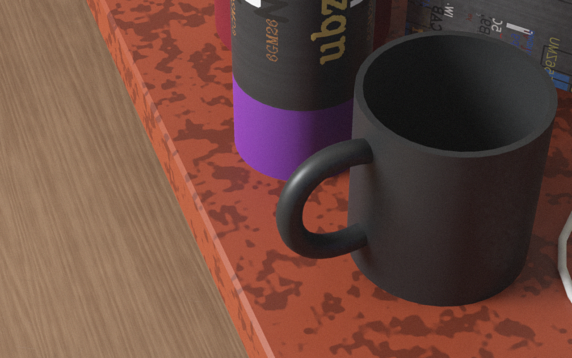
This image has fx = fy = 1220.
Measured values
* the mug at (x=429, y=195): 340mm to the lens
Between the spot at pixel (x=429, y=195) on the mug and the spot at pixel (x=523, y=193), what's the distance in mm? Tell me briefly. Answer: 29 mm
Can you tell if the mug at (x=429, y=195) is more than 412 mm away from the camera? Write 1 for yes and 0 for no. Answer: 0
